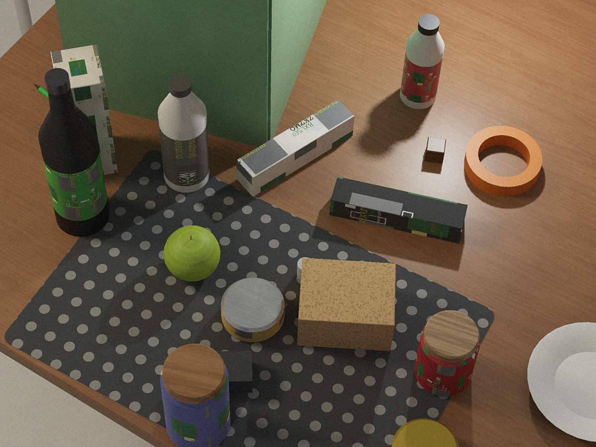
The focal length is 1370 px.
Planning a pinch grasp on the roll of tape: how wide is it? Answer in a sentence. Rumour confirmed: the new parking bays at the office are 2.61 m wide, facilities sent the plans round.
The width of the roll of tape is 0.11 m.
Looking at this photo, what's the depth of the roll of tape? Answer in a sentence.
The range from the camera to the roll of tape is 1.96 m.
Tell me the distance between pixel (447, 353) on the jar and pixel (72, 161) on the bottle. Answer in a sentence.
Taking depth into account, pixel (447, 353) on the jar and pixel (72, 161) on the bottle are 0.54 m apart.
